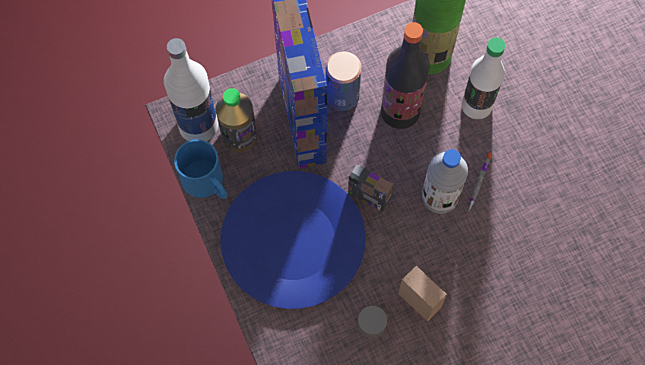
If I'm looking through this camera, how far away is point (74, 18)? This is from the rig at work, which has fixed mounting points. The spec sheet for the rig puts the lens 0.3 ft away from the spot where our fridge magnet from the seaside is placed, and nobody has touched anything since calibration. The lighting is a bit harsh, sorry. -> Approximately 8.9 ft
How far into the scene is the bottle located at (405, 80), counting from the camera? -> Approximately 5.5 ft
